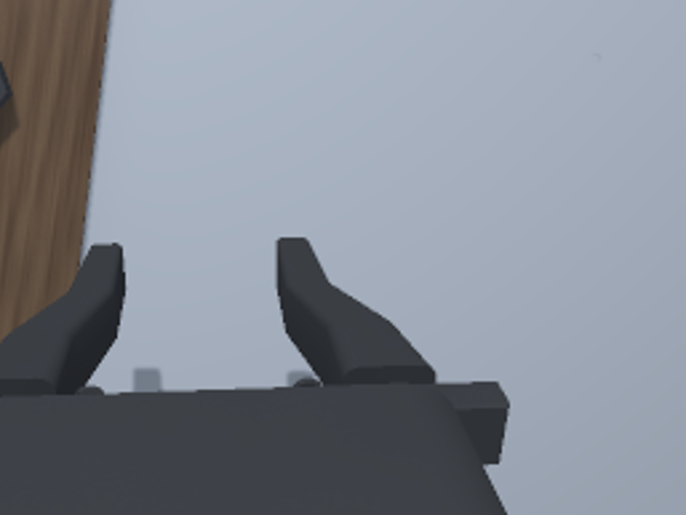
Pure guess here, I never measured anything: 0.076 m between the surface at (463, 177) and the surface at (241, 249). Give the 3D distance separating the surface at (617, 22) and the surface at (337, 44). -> 0.087 m
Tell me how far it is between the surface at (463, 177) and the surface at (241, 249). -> 0.071 m
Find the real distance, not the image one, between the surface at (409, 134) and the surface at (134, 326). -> 0.1 m
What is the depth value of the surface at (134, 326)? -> 0.196 m
